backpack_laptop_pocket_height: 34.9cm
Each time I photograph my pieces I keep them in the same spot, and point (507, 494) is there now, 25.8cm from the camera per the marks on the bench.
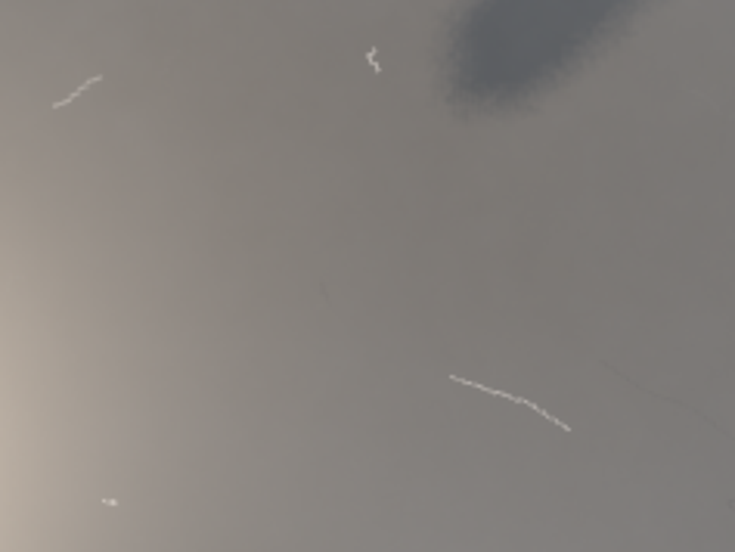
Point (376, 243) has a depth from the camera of 24.1cm.
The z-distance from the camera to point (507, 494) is 25.8cm.
